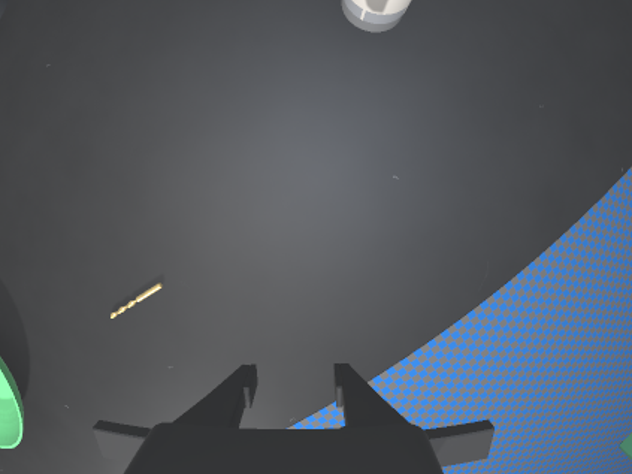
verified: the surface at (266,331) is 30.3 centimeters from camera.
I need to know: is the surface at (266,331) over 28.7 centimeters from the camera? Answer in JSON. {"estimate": true}
